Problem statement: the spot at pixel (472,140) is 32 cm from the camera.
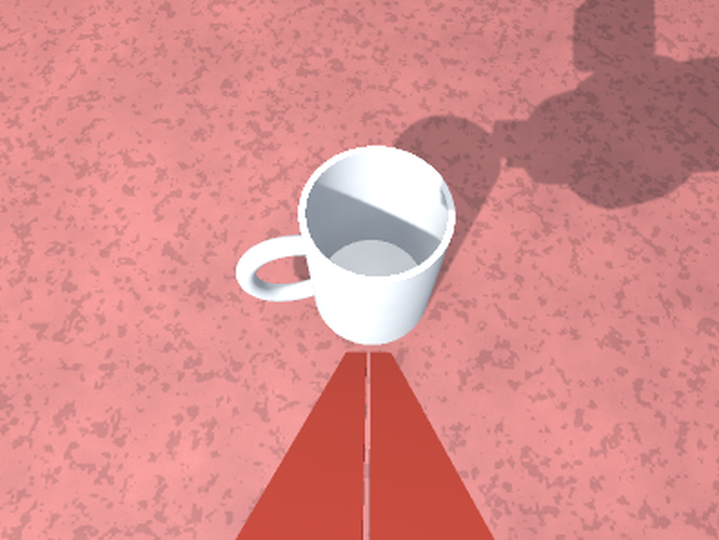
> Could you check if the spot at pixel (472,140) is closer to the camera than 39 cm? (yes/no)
yes
